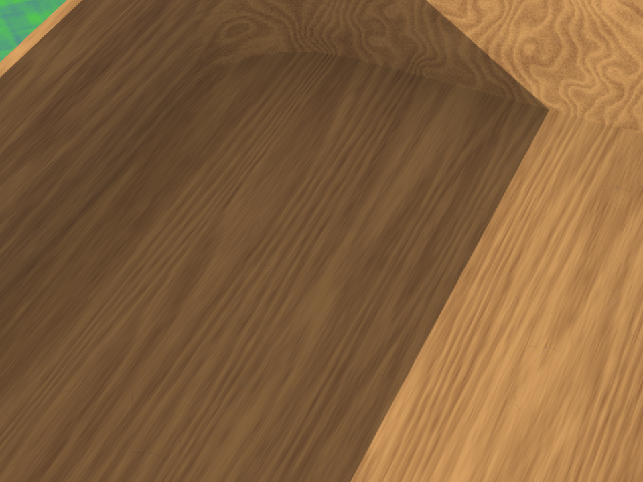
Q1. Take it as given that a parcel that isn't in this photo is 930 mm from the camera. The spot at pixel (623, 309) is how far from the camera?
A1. around 383 mm

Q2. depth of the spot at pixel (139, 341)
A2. around 366 mm

